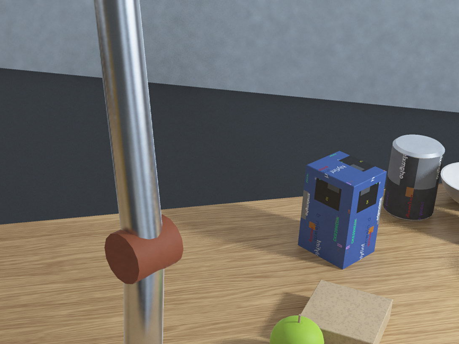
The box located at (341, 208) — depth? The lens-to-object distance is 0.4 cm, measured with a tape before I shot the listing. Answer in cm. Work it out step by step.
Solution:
0.4 cm can't be right, so I'll go by the picture.
Real span ~ 14.8 cm
Edges: (331, 263), (348, 154)
Span in pixels = sqrt((348 - 331)**2 + (263 - 154)**2) = 110 px
Focal length ~ 850 px
Distance from the camera = focal length * real span / span in pixels = 850 * 14.8 / 110 = 114.4 cm
